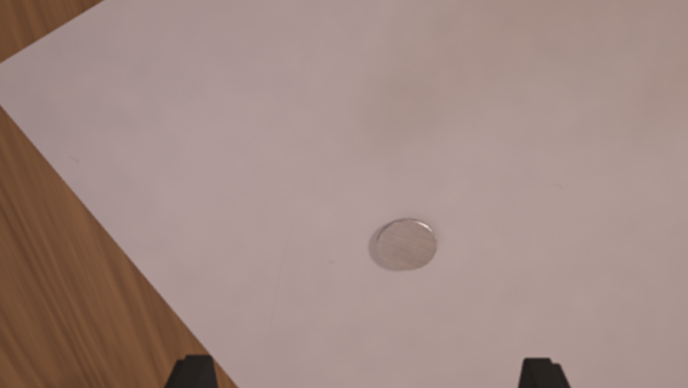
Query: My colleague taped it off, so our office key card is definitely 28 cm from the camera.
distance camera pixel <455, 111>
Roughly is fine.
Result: 16 cm.
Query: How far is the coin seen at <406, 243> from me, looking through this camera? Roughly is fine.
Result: 18 cm.
